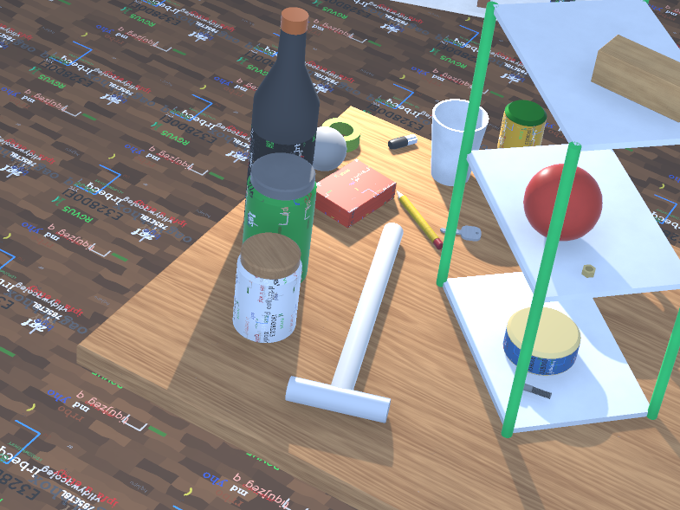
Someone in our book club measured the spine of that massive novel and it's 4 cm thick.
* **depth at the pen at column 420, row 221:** 199 cm
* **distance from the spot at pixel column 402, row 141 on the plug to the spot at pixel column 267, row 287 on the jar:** 44 cm
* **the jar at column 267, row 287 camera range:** 175 cm
